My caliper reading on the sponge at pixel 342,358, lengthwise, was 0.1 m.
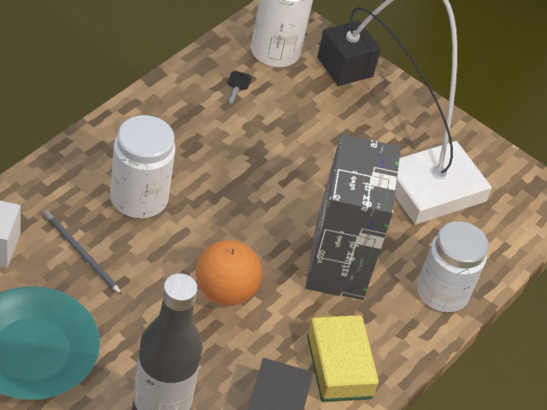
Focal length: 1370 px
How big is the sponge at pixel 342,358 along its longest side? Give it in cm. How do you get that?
Real size = 10.0 cm (given)
Answer: 10.0 cm
